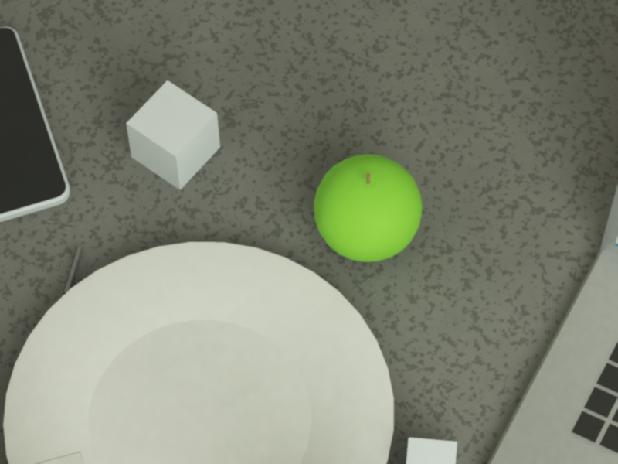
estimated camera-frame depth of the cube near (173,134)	154 centimetres
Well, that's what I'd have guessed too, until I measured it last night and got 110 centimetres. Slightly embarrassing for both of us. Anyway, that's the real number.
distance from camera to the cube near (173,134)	110 centimetres
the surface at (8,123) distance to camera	113 centimetres
